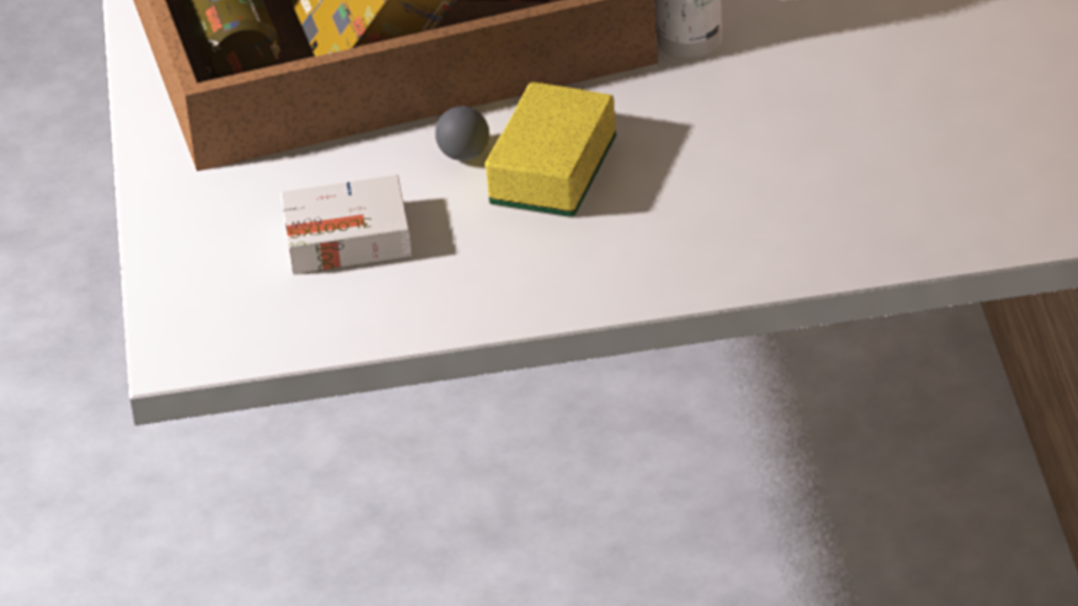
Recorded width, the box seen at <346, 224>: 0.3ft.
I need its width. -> 0.3ft
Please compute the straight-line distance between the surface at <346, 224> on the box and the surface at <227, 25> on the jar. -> 0.8ft
